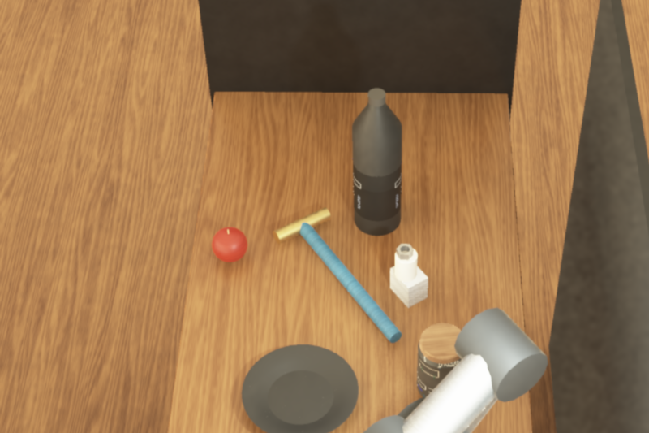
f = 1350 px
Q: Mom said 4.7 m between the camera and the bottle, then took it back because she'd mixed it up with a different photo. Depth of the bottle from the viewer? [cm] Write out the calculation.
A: Physical size: about 8.5 cm
Opposite edges: (353, 162), (401, 162)
Apparent size = 401 - 353 = 48 px
Distance = focal length * physical size / apparent size = 1350 * 8.5 / 48 = 239.1 cm
